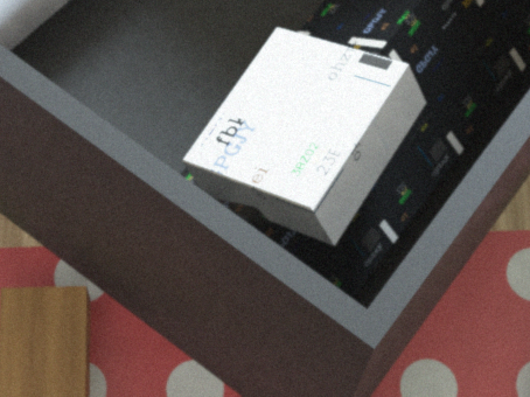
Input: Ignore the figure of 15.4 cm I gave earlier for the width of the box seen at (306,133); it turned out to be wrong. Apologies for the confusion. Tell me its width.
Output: 7.6 cm
